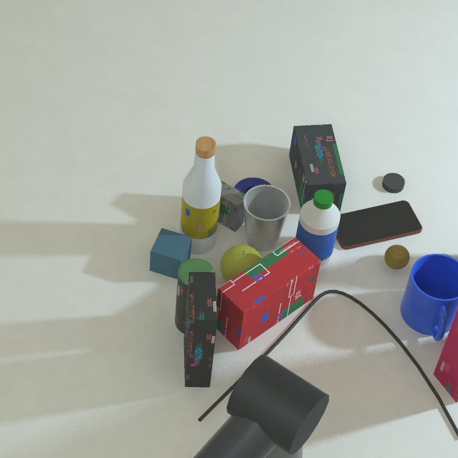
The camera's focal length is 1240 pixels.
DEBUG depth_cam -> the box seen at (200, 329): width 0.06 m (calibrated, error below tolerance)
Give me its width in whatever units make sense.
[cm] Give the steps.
Physical span ≈ 6.0 cm (from the question)
So the width is 6.0 cm.
